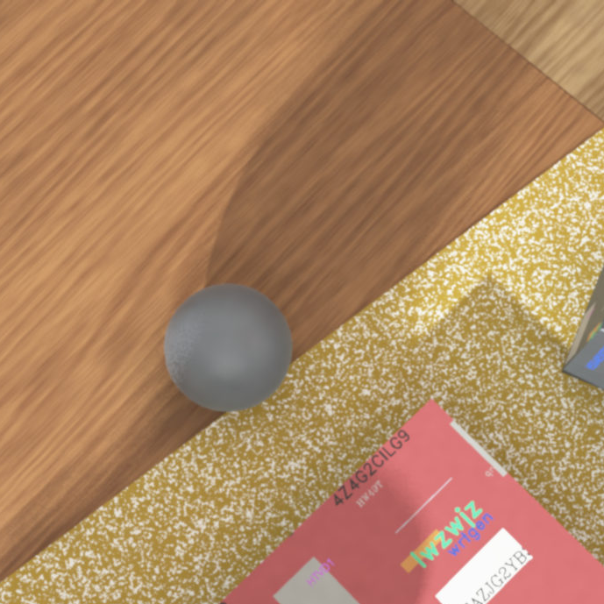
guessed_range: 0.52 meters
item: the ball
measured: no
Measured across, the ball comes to 0.055 meters.
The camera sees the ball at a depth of 0.619 meters.
